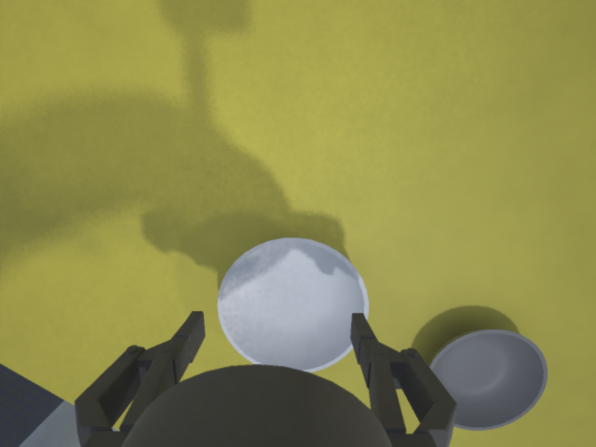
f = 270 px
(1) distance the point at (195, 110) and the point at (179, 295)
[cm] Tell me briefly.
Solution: roughly 14 centimetres
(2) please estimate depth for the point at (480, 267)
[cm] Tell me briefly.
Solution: It's 20.9 centimetres away.
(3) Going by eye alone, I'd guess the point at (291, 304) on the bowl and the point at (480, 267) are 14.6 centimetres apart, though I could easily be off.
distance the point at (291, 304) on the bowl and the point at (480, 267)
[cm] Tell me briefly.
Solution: About 14.7 centimetres, straight-line.
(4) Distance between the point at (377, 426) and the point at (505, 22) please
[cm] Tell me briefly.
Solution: Roughly 23.1 centimetres in a straight line.
